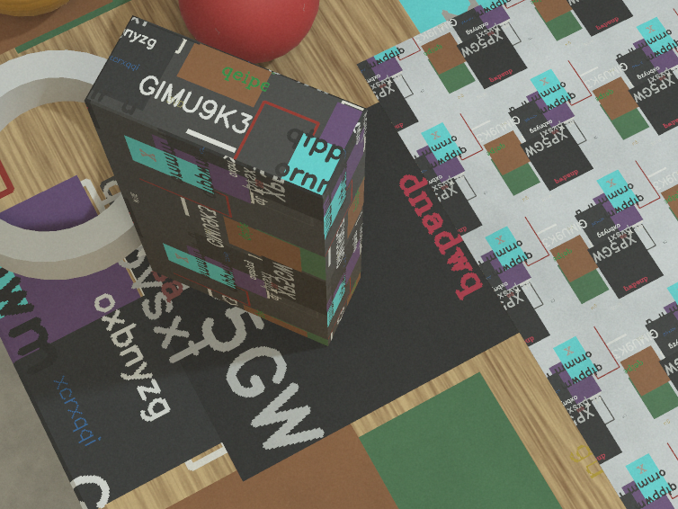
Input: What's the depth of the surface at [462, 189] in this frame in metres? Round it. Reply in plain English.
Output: The depth of the surface at [462, 189] is 0.62 m.
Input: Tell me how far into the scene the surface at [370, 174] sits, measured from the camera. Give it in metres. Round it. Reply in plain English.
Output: The z-distance from the camera to the surface at [370, 174] is 0.62 m.
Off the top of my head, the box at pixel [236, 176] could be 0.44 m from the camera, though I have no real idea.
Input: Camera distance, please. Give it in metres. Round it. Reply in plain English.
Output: The box at pixel [236, 176] has a depth from the camera of 0.45 m.
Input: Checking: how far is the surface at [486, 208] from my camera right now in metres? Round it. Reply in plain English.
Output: The camera sees the surface at [486, 208] at a depth of 0.61 m.
